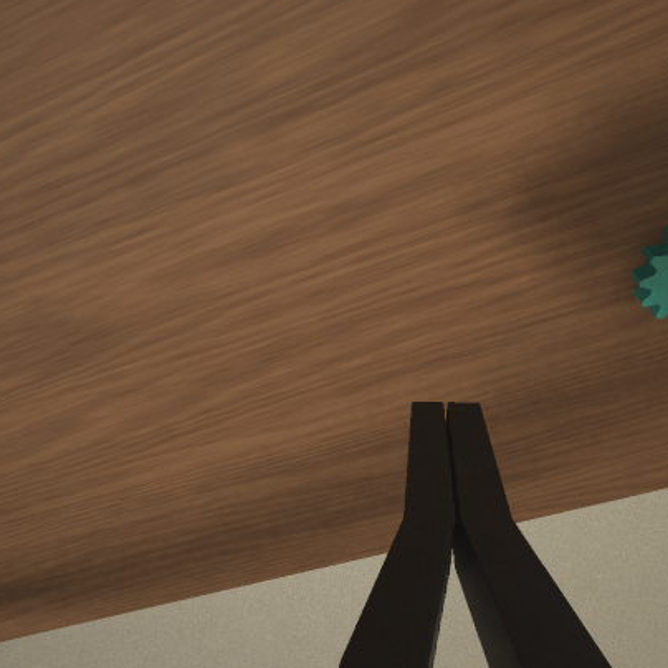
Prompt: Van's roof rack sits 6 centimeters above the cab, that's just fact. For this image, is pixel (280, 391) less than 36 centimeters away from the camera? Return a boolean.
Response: True

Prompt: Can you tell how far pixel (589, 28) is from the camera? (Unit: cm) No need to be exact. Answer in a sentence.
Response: The camera is 15 centimeters from pixel (589, 28).

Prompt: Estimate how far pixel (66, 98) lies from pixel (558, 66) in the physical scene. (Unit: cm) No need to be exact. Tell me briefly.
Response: Roughly 16 centimeters in a straight line.

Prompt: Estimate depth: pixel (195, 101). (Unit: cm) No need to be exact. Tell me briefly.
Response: 17 centimeters.

